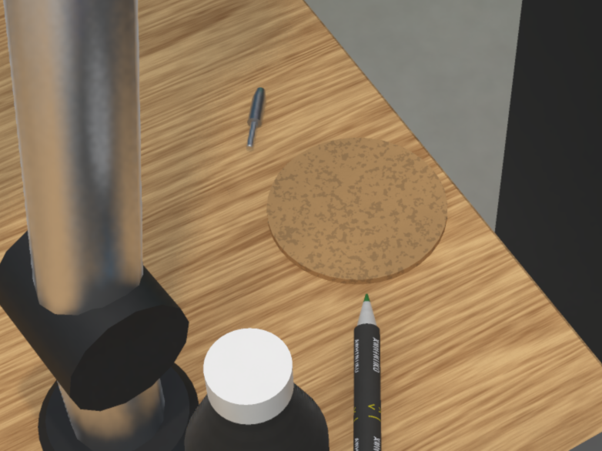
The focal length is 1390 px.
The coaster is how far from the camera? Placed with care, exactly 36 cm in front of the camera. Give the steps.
Distance from the camera ≈ 36.0 cm, as given
Answer: 36.0 cm
